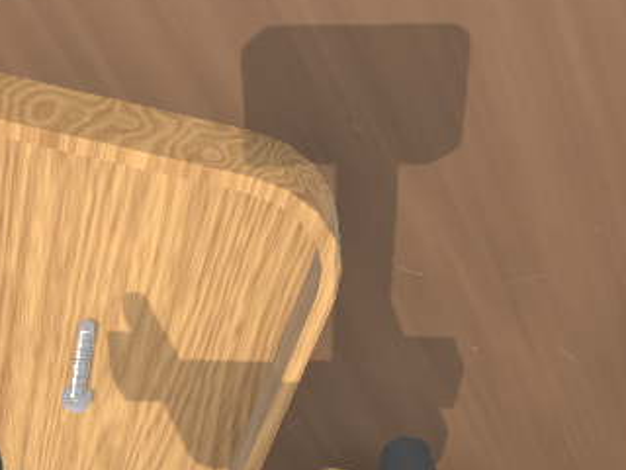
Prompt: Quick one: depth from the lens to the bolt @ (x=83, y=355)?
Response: approximately 24.7 centimetres

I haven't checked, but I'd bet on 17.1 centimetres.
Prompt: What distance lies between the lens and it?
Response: approximately 24.7 centimetres

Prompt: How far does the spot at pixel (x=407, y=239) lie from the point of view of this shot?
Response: approximately 23.5 centimetres

